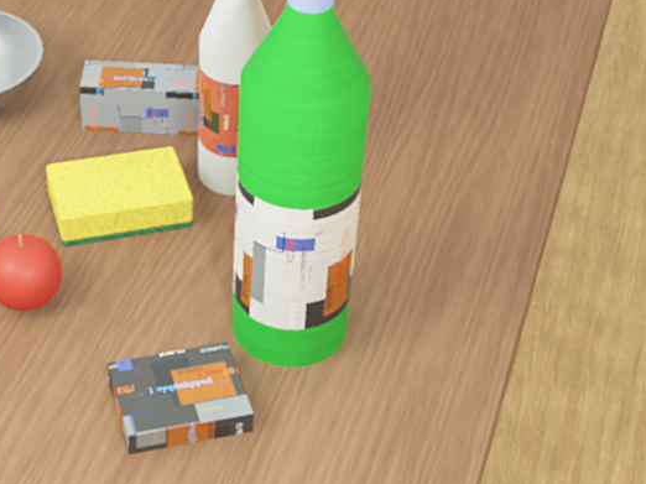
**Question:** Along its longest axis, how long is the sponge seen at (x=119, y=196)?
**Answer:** It measures roughly 0.112 metres.

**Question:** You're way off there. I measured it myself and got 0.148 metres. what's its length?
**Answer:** That's given as 0.148 metres.

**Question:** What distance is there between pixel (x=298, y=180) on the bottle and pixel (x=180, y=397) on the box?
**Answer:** 0.246 metres

